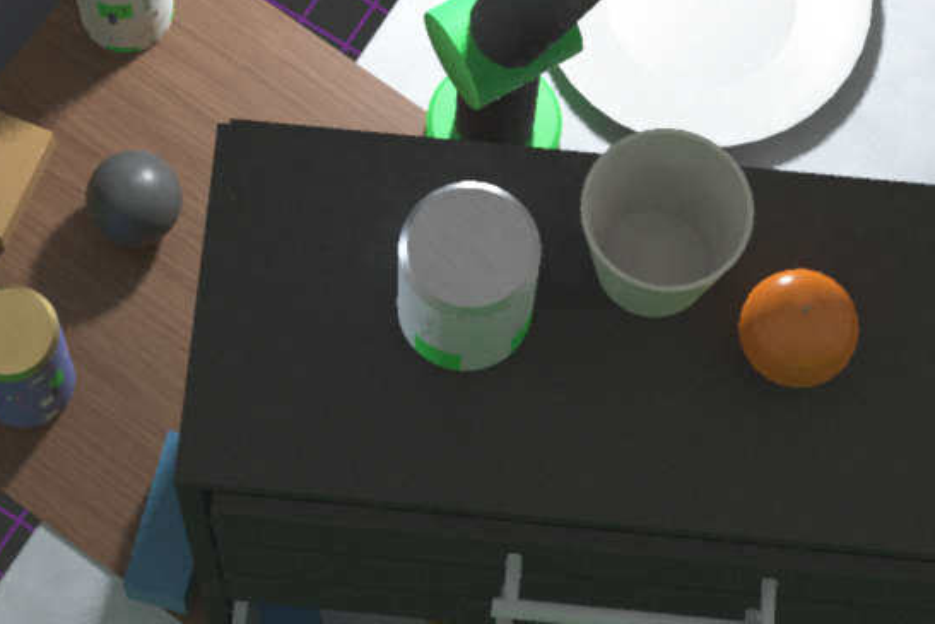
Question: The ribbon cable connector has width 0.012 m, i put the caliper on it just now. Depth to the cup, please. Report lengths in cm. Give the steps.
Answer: True size ~ 9.6 cm
Endpoints: (598, 278), (725, 151)
Size in the image = sqrt((725 - 598)**2 + (278 - 151)**2) = 180 px
Focal length ~ 3250 px
Depth = focal length * true size / size in the image = 3250 * 9.6 / 180 = 173.3 cm
